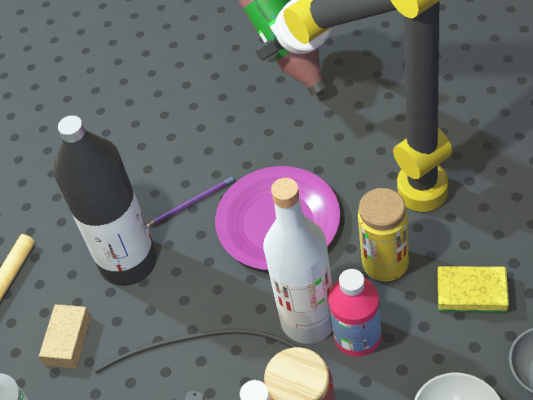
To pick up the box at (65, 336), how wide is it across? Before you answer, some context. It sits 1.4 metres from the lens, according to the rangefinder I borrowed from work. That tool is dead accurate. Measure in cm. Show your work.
Distance ≈ 140.0 cm (given)
Edge pixels: (46, 331), (83, 341)
Size in the image = √((83 − 46)² + (341 − 331)²) = 38 px
Focal length ≈ 1020 px
Physical size = distance × size in the image ÷ focal length = 140.0 × 38 ÷ 1020 = 5.2 cm
